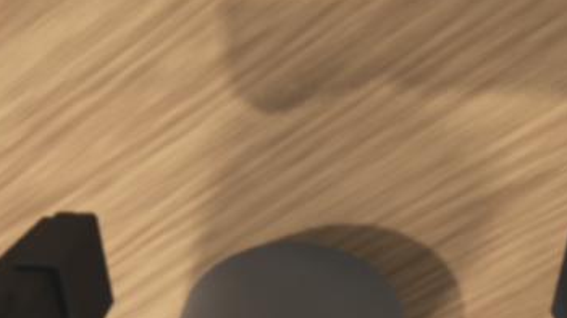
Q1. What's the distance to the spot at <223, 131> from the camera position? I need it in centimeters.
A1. 19.7 cm from the camera.

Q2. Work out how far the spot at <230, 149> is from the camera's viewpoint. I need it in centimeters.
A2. The camera is 19.9 cm from the spot at <230, 149>.

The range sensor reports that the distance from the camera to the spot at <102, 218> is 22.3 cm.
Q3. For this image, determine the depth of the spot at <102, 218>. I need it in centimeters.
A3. I'll go with the given 22.3 cm.

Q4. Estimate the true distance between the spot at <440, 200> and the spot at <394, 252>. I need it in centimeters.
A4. Straight line: 2.8 cm.

